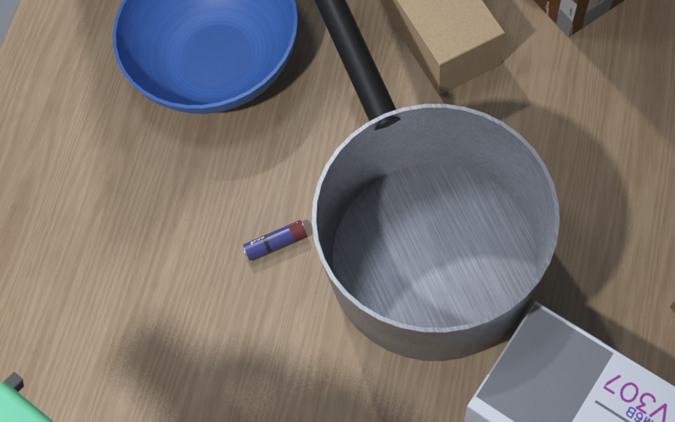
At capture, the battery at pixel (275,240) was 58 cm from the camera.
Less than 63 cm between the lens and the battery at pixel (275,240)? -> Yes
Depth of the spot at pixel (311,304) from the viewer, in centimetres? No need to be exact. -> About 57 cm
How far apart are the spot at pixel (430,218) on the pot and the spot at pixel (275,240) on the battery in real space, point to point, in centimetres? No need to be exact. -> About 10 cm
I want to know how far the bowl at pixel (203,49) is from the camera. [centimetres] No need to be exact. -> About 65 cm
